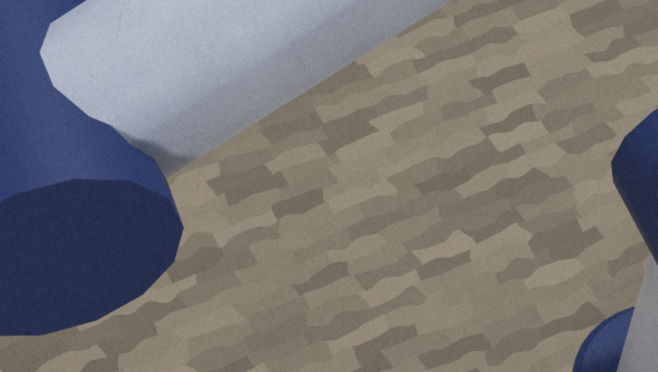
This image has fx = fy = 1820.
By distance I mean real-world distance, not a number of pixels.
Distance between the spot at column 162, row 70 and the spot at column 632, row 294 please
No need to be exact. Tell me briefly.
My estimate is 51 cm.
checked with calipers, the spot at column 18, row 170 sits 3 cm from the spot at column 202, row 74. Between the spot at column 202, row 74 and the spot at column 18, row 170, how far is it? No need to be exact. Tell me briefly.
3 cm, as you mentioned.
